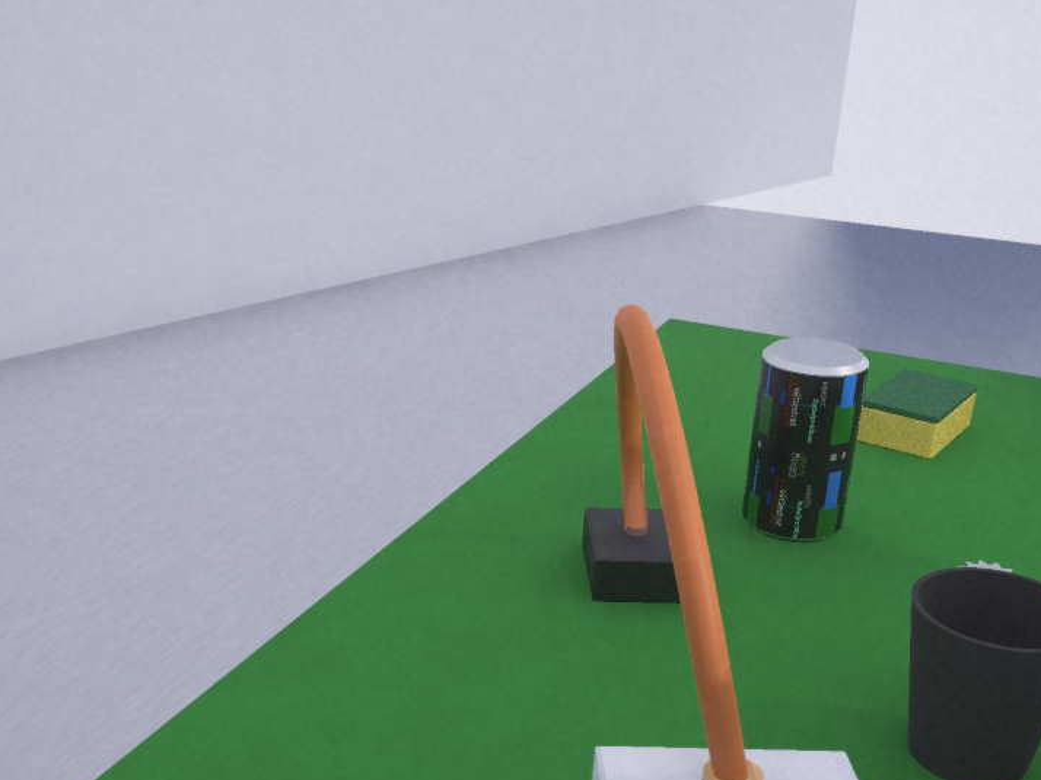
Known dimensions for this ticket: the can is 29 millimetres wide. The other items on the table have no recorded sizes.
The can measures 29 millimetres across.
